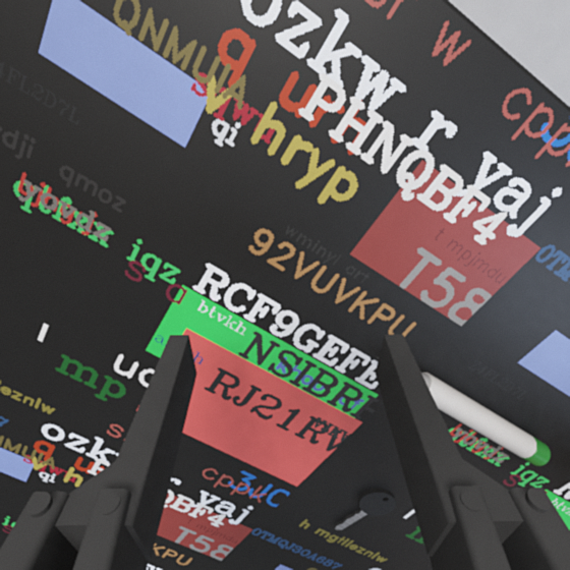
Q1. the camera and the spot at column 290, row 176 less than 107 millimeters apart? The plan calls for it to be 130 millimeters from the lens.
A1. no

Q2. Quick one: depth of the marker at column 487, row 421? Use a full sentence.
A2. The distance between the lens and the marker at column 487, row 421 is 189 millimeters.

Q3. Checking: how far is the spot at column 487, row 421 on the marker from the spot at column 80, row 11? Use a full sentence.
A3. From the spot at column 487, row 421 on the marker to the spot at column 80, row 11 it is 264 millimeters.

